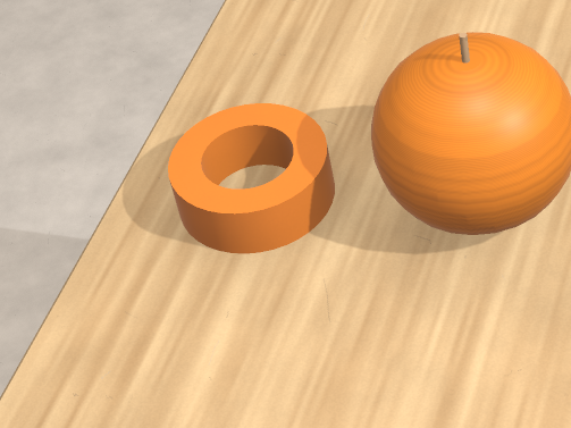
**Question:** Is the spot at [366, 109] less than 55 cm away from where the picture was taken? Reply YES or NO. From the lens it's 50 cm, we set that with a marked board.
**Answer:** YES

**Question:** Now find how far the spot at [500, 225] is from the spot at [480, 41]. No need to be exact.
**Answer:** 5 cm

